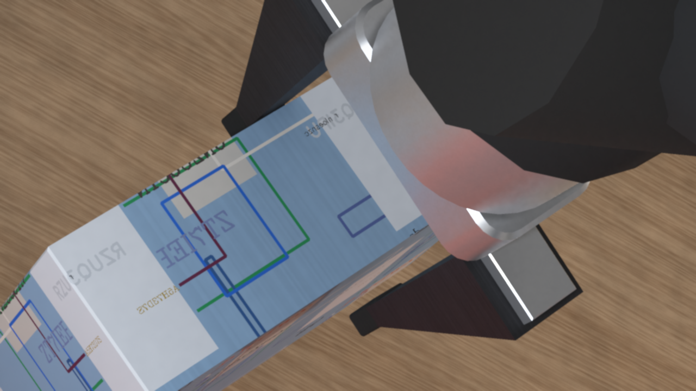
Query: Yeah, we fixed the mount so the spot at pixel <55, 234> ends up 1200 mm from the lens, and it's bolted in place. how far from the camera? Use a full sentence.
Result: Relative to the camera, the spot at pixel <55, 234> sits at a depth of 1200 mm.
